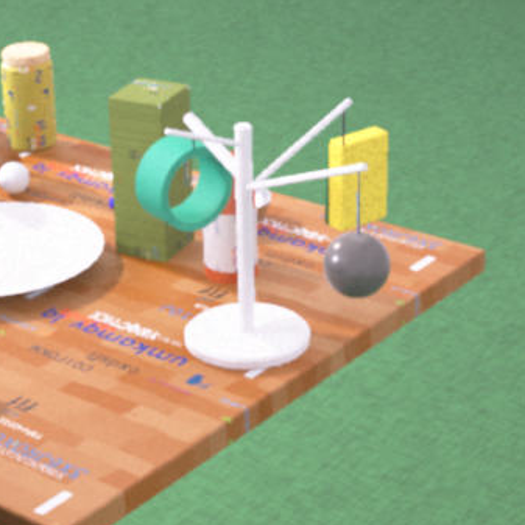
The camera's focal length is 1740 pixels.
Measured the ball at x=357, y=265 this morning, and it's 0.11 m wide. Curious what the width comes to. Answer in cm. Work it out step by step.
Physical span ≈ 11.0 cm (your figure)
No estimate is needed, so the answer is 11.0 cm.
